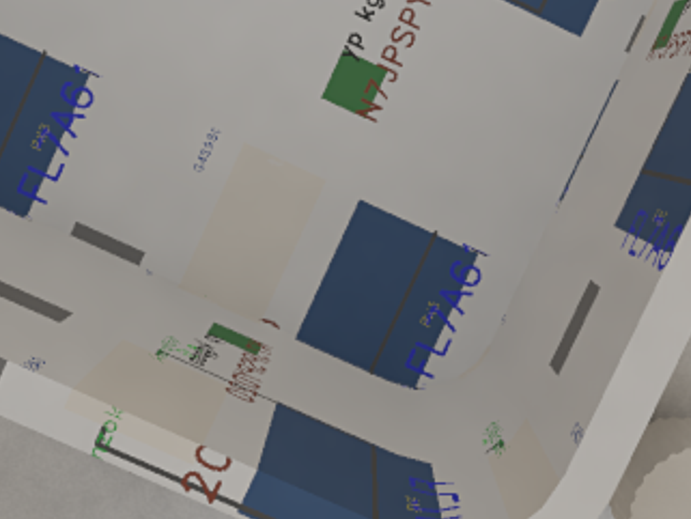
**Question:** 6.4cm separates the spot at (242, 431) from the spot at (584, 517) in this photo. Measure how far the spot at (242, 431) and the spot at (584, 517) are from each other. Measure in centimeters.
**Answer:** 6.4cm

